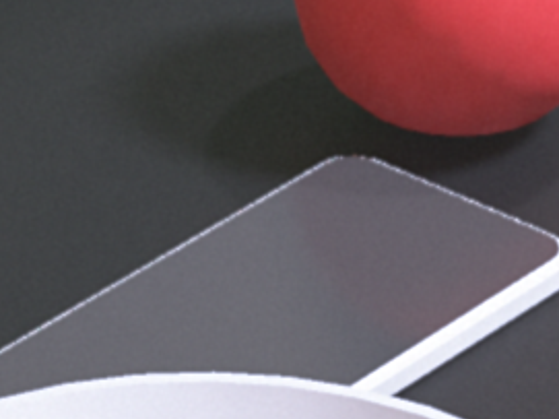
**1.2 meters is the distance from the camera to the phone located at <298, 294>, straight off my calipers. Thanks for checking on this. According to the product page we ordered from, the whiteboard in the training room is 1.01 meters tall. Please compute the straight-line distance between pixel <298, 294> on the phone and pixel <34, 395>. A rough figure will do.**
As the crow flies, pixel <298, 294> on the phone to pixel <34, 395> is 0.12 meters.

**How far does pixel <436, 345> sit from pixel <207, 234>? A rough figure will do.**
The vector from pixel <207, 234> to pixel <436, 345> has a length of 0.07 meters.

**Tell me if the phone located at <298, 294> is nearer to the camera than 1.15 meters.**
nope

